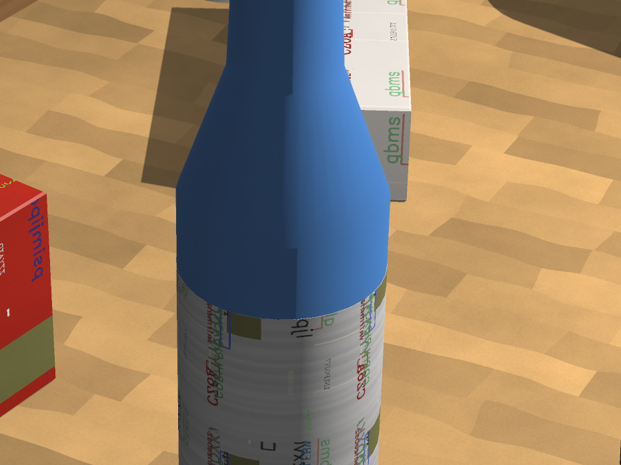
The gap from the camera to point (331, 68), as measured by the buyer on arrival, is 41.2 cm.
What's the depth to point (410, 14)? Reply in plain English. That's 73.8 cm.
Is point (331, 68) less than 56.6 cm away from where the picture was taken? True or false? True.
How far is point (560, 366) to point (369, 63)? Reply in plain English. Straight line: 12.5 cm.
